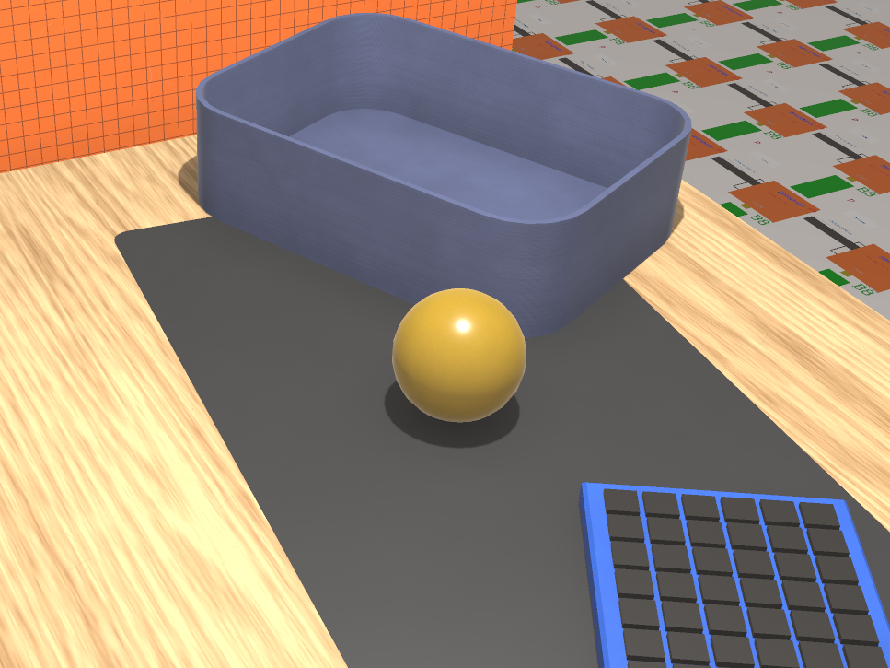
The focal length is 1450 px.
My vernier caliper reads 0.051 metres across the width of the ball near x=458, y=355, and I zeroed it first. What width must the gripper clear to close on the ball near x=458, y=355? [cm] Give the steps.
Real span = 5.1 cm, as given
Answer: 5.1 cm
